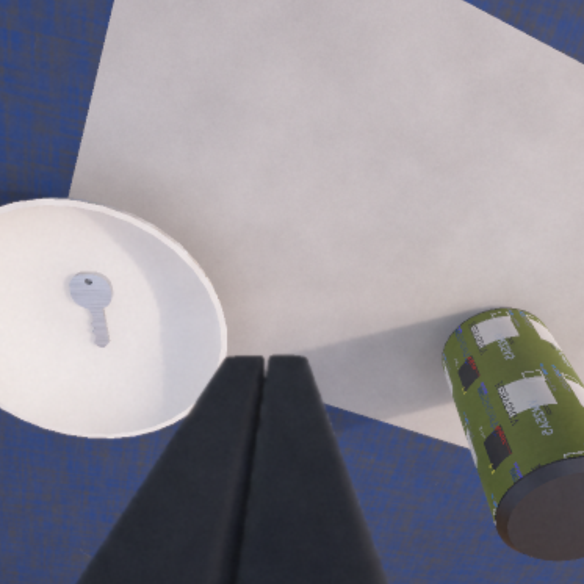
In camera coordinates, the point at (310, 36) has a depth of 259 mm.
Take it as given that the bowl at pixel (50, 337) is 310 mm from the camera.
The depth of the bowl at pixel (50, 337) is 310 mm.
